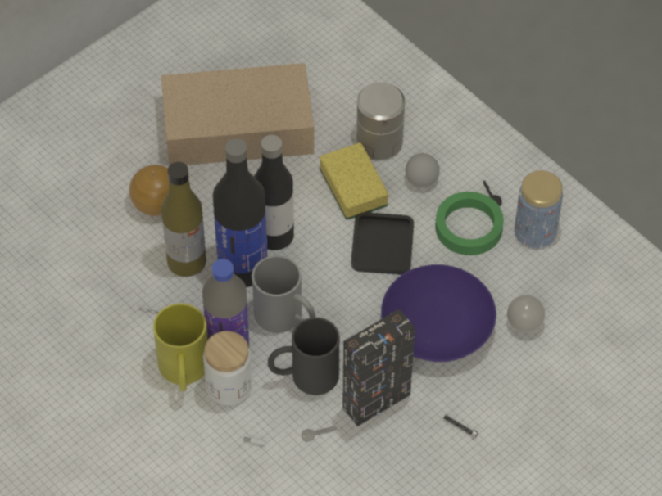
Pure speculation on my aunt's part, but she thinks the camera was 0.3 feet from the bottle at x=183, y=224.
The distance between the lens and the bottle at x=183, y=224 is 10 feet.
